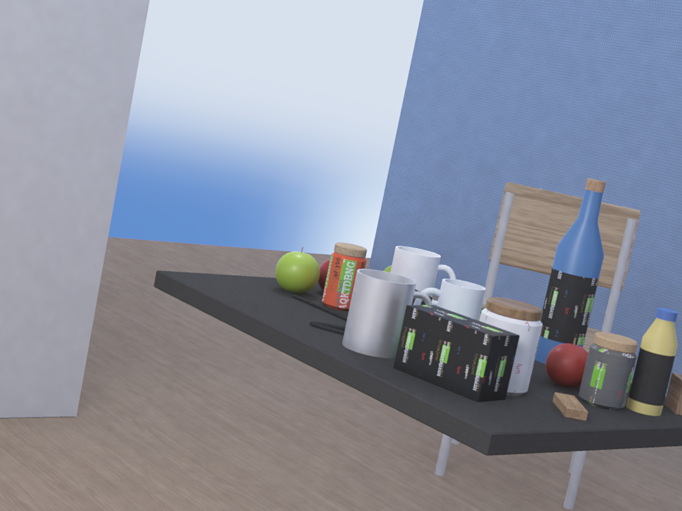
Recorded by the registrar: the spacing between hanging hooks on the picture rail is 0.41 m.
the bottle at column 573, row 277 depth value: 2.09 m
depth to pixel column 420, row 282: 2.28 m
